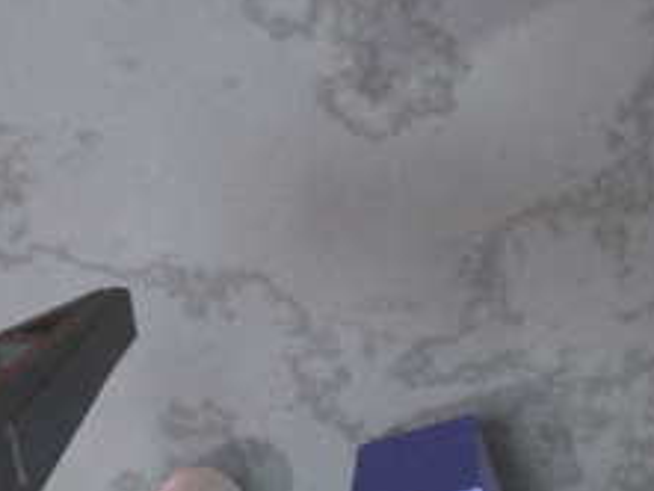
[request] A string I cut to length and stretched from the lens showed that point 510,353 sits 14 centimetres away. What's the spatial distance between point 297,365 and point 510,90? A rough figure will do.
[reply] About 6 centimetres.
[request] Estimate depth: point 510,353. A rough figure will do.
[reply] 14 centimetres.
